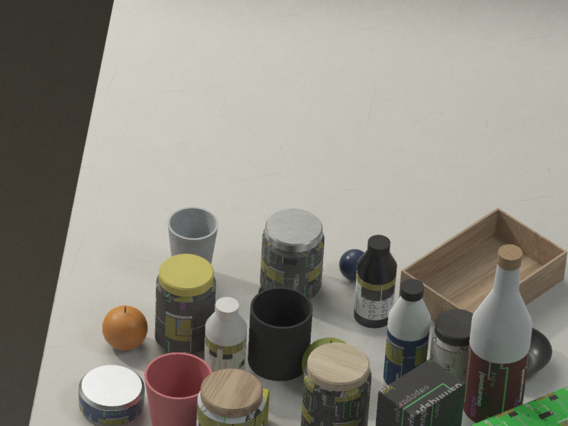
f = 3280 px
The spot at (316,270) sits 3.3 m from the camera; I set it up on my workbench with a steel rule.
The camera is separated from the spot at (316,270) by 3.3 m.
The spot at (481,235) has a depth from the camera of 3.4 m.
